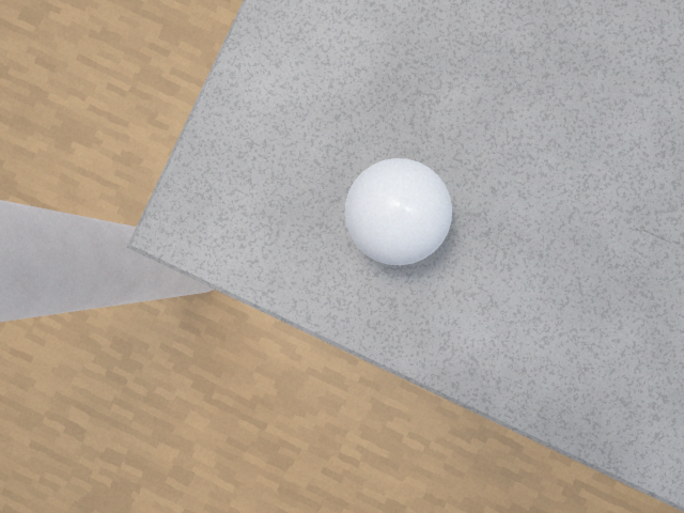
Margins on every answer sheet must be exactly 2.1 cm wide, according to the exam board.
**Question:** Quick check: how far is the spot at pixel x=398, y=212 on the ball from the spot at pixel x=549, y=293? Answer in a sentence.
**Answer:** My estimate is 8.1 cm.

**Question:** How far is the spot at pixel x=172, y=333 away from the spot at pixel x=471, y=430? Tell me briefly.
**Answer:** Looks like 52.7 cm.

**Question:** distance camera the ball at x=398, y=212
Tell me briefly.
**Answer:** 19 cm or so.

